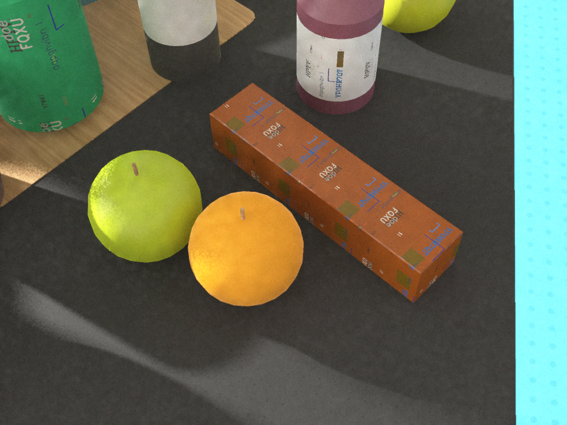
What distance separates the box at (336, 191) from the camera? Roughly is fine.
around 52 cm
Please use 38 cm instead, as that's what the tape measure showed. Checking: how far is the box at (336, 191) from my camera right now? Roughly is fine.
38 cm
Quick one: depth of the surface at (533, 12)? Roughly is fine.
around 131 cm
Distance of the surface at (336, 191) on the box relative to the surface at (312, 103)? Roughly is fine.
around 9 cm
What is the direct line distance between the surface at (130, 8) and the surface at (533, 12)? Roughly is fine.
around 99 cm
